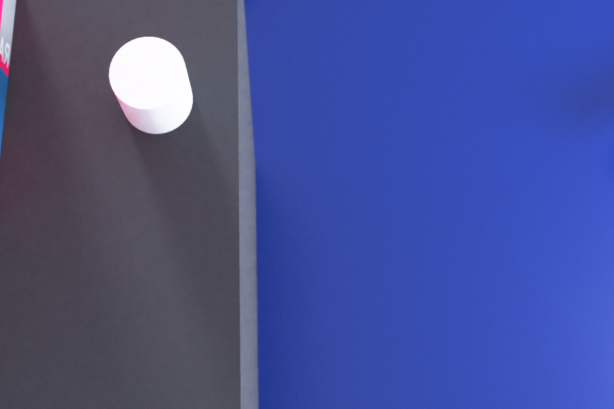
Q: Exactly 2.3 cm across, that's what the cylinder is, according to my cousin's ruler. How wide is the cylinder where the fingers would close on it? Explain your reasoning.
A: Actual size = 2.3 cm, as given
Answer: 2.3 cm
